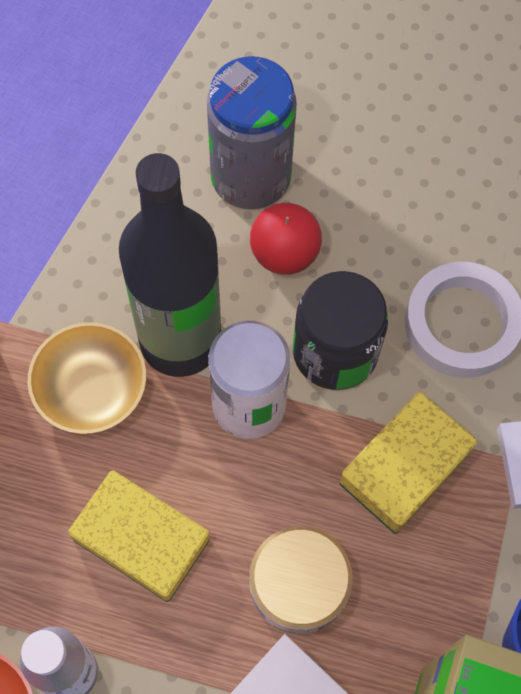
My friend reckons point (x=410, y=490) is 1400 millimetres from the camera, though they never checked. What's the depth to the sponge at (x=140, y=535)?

969 millimetres

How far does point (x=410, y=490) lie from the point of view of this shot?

979 millimetres

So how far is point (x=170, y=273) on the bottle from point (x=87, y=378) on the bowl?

218 millimetres

